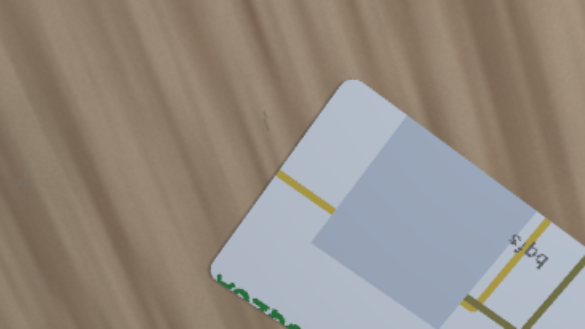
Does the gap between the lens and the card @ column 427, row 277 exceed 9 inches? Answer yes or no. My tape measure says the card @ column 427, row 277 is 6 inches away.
No
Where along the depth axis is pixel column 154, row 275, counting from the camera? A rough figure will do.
6 inches
